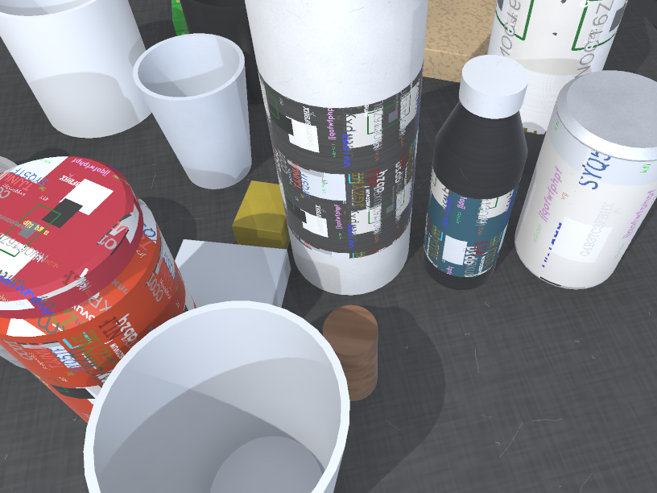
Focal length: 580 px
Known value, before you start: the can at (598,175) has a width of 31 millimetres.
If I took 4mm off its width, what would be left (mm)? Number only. 27
